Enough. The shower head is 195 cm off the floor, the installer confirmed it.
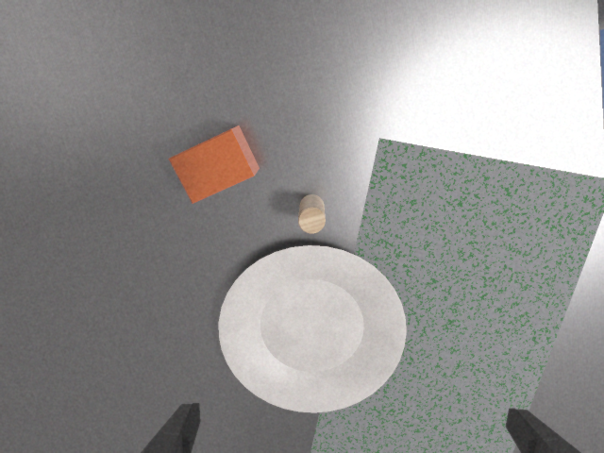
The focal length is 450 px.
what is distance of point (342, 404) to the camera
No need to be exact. About 47 cm.
